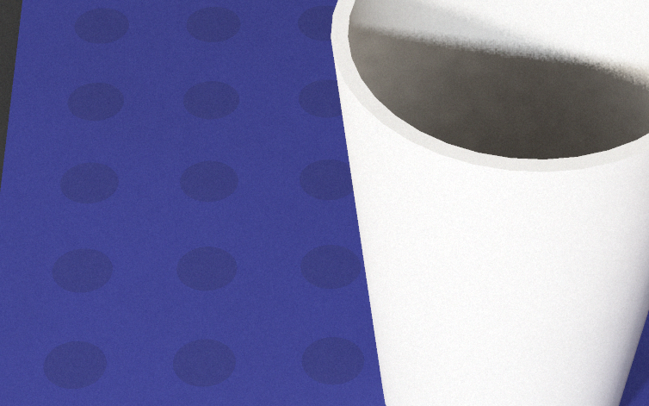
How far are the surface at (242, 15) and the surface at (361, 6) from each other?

About 14.3 cm apart.

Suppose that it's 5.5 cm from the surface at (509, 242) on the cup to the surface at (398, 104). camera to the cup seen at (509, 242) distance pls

39.9 cm.

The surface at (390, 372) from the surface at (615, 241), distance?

It comes to 6.8 cm.

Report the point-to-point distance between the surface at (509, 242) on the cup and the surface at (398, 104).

It's 5.5 cm.

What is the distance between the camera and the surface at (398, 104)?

That's 44.5 cm.

